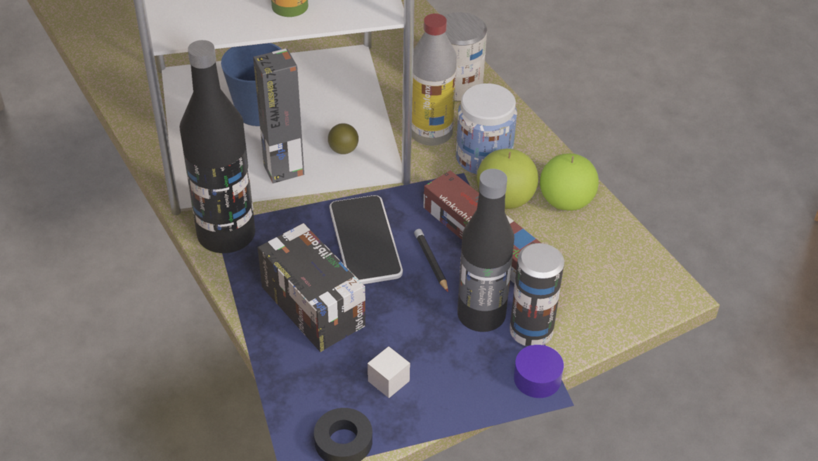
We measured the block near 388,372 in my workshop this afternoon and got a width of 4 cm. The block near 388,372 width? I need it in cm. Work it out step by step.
Physical span ≈ 4.0 cm (from the question)
So the width is 4.0 cm.
